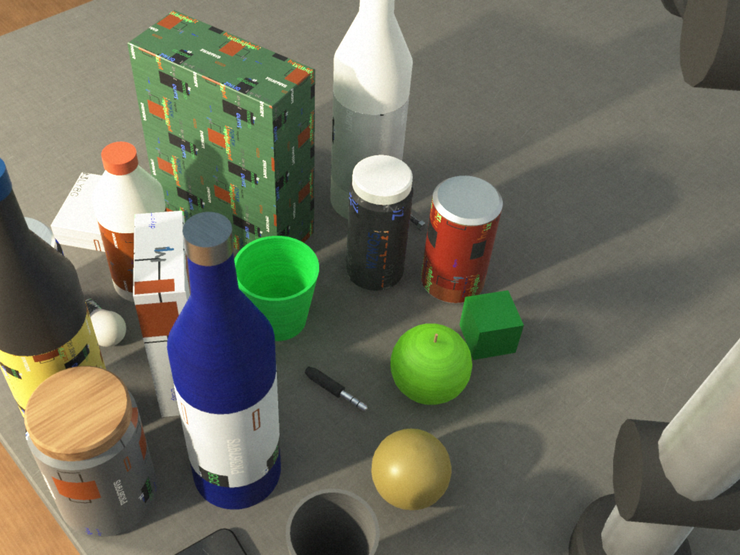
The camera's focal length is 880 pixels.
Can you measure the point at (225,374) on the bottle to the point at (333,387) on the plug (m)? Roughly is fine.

Approximately 0.23 metres.

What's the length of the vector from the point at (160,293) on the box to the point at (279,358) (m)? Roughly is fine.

Somewhere around 0.2 metres.

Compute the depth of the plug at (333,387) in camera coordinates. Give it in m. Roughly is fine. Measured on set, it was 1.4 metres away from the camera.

The camera is 1.4 metres from the plug at (333,387).

